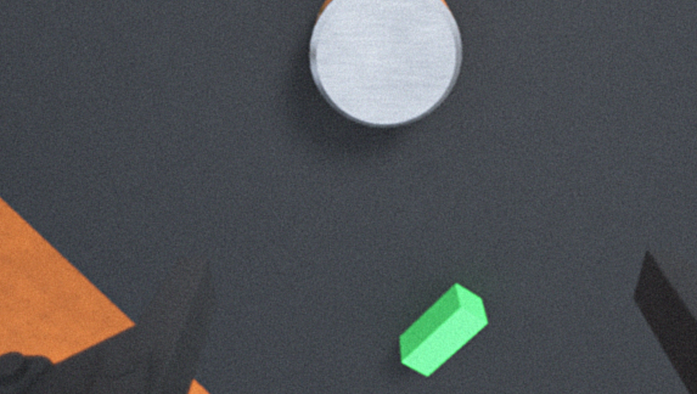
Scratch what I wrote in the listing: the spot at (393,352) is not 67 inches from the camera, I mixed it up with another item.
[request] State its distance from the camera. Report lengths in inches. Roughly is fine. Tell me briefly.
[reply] Looks like 19 inches.
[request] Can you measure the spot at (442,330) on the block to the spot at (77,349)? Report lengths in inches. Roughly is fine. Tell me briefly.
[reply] 57 inches or so.
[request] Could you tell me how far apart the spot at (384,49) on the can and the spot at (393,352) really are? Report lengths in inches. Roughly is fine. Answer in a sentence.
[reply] That's roughly 11 inches.
